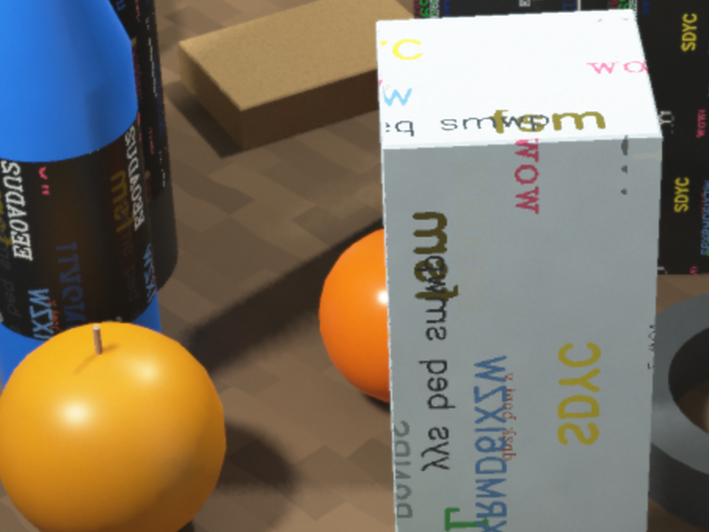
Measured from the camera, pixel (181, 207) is 98.4 centimetres away.
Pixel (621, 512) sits 70.5 centimetres from the camera.
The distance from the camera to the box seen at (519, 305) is 66.1 centimetres.
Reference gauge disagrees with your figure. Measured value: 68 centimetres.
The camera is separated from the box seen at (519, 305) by 68 centimetres.
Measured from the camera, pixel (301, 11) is 109.6 centimetres away.
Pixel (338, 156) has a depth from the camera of 103.9 centimetres.
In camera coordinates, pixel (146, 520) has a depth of 81.1 centimetres.
